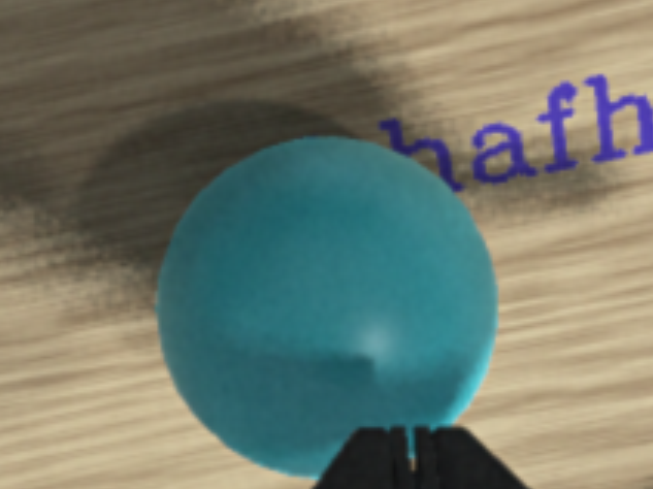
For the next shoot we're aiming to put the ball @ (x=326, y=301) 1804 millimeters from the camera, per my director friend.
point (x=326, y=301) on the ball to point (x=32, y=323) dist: 88 millimeters.
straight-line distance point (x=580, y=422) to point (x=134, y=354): 98 millimeters.
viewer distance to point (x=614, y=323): 214 millimeters.
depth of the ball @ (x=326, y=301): 149 millimeters.
